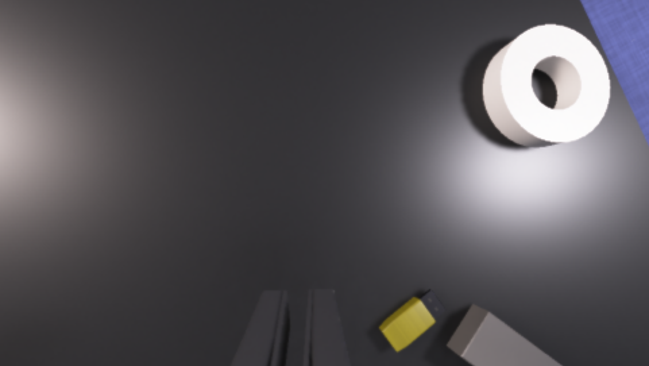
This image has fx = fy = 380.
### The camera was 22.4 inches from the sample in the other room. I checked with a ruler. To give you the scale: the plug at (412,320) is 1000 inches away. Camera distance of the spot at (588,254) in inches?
Depth: 8.9 inches.

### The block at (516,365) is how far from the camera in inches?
Estimated at 7.8 inches.

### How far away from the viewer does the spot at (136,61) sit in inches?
8.1 inches or so.

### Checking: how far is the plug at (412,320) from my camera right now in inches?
It looks closer to 8 inches, so I'd double-check that 1000 inches.

